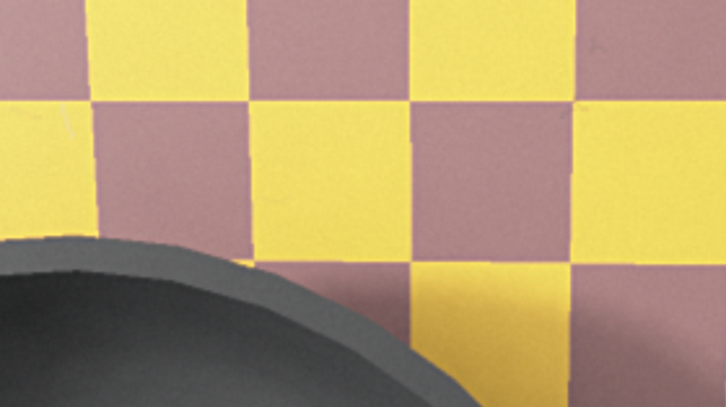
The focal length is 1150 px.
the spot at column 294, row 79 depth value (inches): 4.6
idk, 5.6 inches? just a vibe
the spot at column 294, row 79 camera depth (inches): 4.6
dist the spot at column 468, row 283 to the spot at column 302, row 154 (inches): 0.8
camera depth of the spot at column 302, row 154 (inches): 4.6
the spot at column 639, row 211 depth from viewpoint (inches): 4.5
